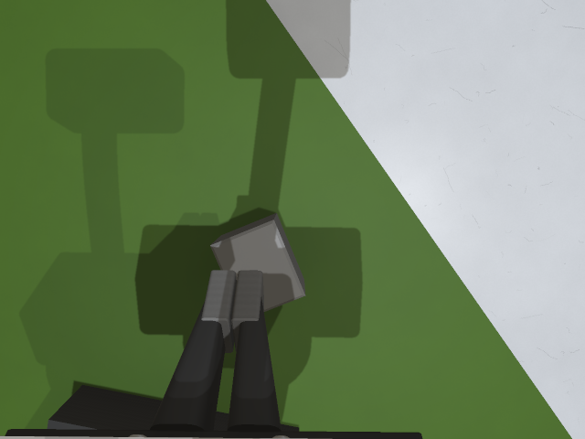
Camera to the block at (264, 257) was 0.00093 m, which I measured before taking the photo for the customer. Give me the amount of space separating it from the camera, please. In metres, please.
About 0.211 m, going by the photo. Is 0.00093 m a typo?
